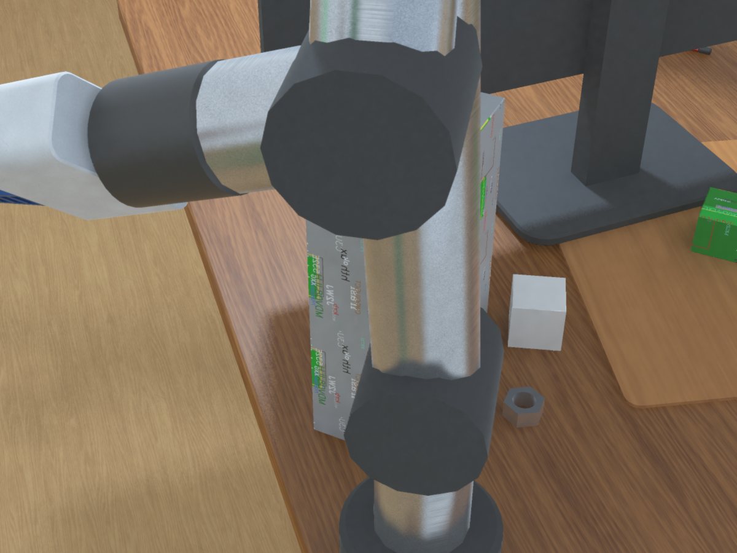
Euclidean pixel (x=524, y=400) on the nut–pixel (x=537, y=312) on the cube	7 centimetres.
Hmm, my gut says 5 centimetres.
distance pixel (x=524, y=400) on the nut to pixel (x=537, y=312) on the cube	7 centimetres.
